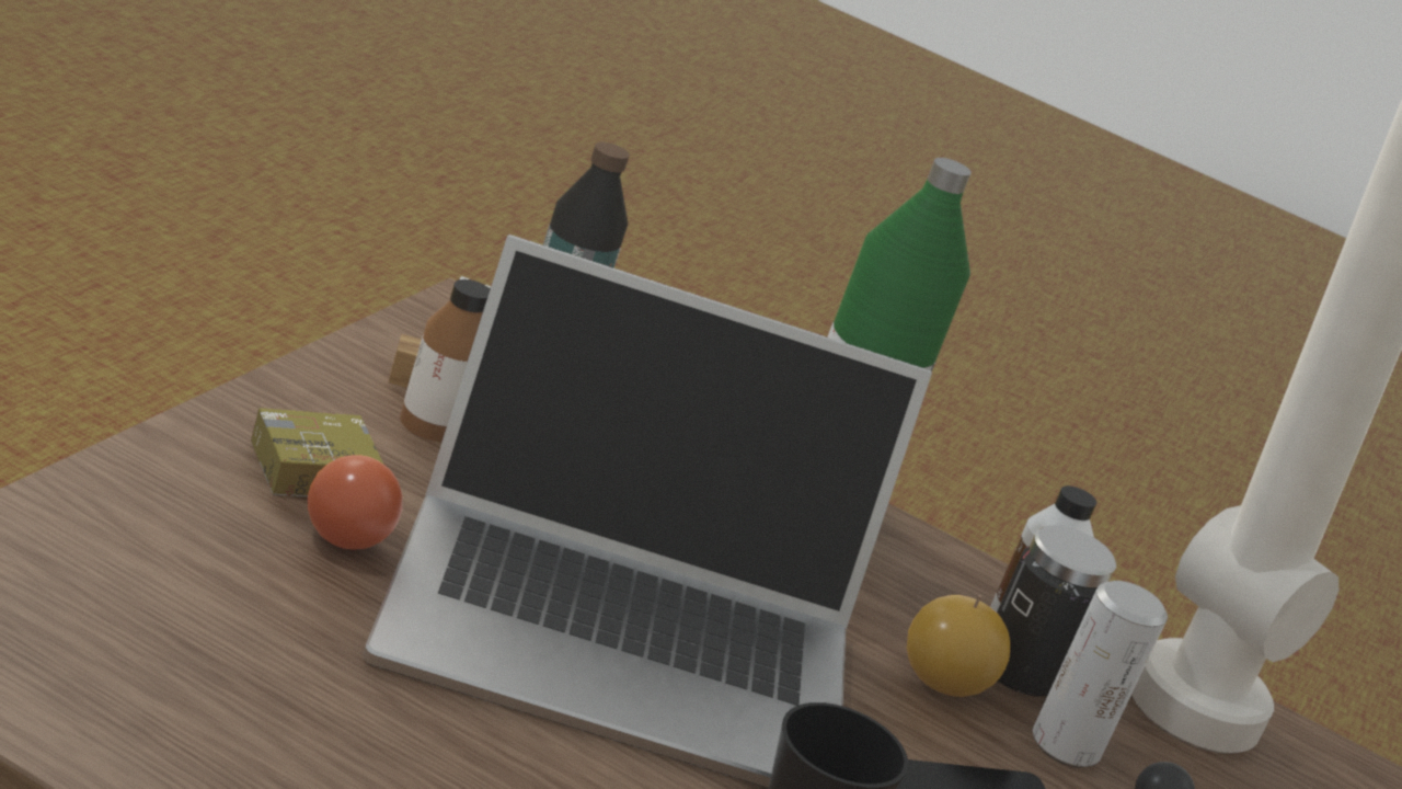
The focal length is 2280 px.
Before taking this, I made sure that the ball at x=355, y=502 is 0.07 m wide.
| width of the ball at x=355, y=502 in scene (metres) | 0.07 |
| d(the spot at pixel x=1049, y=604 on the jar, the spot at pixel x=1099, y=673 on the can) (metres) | 0.09 |
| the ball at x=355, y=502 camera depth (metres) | 1.72 |
